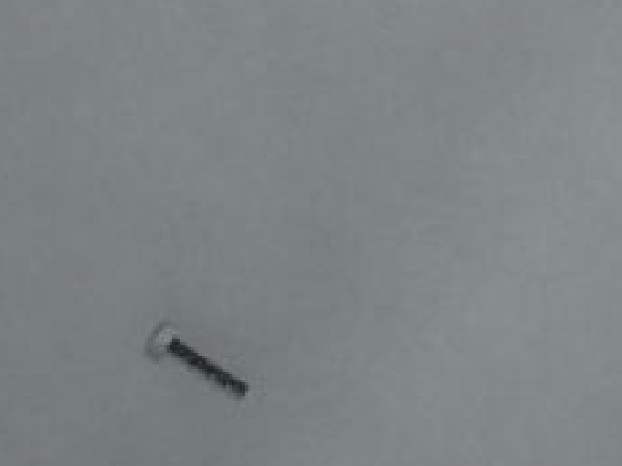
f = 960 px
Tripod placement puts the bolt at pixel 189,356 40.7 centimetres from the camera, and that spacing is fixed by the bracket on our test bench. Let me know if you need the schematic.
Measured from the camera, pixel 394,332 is 41.3 centimetres away.
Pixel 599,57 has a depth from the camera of 37 centimetres.
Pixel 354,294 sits 40.7 centimetres from the camera.
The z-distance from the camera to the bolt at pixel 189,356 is 40.7 centimetres.
